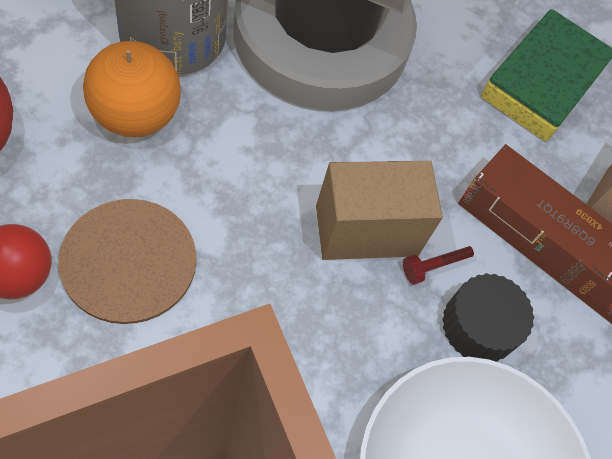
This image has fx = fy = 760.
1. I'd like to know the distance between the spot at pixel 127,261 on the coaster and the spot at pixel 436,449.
9.1in.
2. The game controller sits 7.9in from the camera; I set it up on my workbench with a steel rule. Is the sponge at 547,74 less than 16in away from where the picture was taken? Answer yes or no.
No.
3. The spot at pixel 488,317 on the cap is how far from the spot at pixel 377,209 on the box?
4in.
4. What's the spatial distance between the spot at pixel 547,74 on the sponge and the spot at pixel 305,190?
8.4in.
